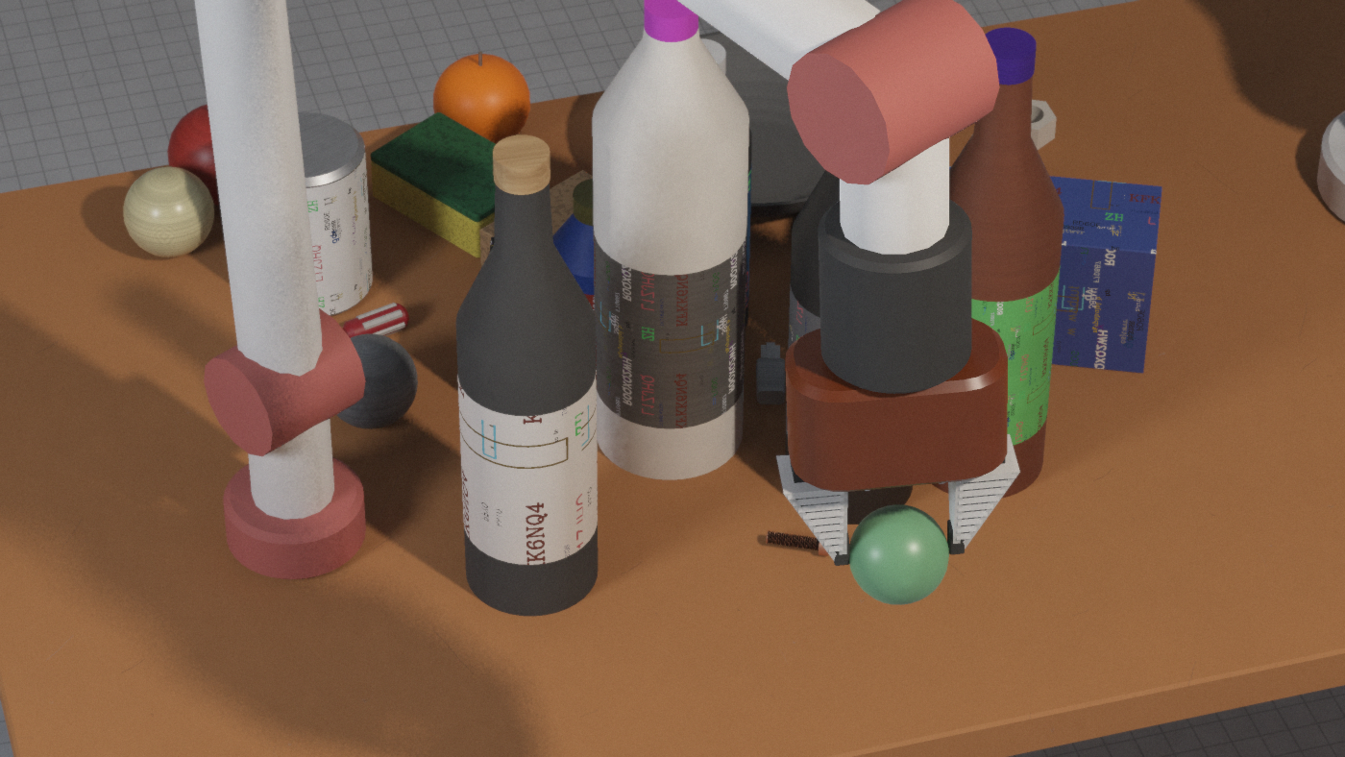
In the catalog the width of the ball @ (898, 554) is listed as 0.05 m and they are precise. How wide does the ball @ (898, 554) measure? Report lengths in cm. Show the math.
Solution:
True span ≈ 5.0 cm (given)
So the width is 5.0 cm.
